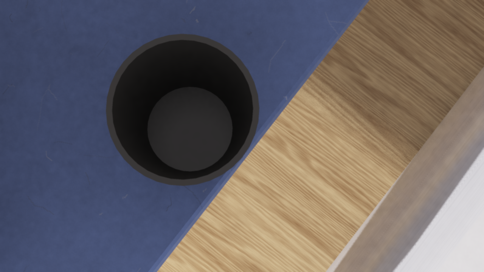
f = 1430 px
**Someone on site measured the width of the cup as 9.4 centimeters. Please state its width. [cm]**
The cup has a width of 9.4 centimeters.

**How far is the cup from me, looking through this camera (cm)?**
The depth of the cup is 98.4 centimeters.

